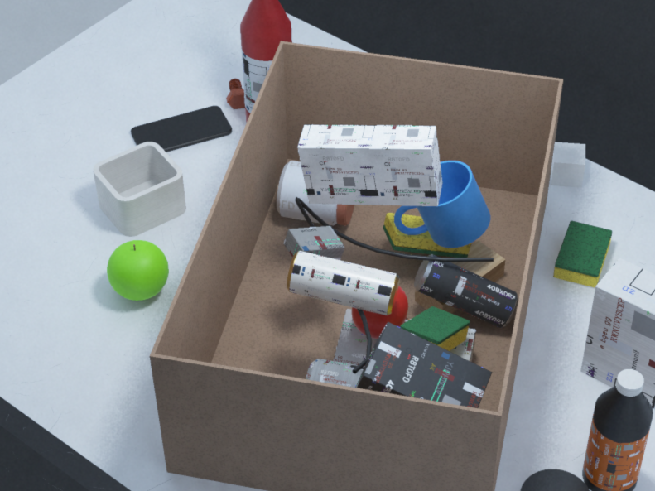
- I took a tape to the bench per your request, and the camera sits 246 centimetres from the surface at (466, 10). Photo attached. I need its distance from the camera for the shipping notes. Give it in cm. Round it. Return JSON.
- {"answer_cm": 246}
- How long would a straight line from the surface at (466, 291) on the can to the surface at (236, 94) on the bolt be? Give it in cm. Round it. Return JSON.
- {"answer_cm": 57}
